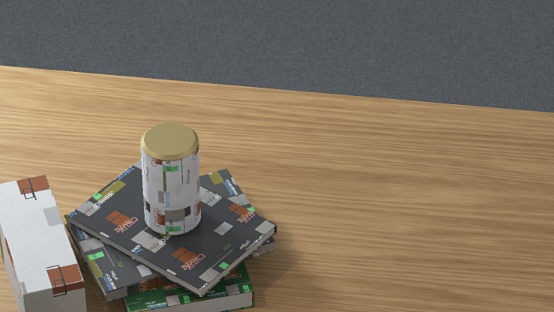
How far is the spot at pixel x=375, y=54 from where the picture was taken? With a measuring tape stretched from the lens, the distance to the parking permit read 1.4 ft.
approx. 13.2 ft
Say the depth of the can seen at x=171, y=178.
approx. 6.9 ft
